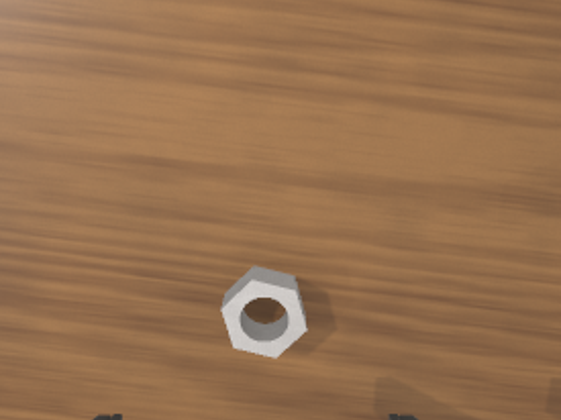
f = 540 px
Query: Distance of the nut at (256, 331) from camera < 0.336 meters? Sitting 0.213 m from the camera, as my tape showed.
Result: yes
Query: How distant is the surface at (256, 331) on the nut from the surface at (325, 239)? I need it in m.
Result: 0.045 meters
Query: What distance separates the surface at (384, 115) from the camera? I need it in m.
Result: 0.2 meters
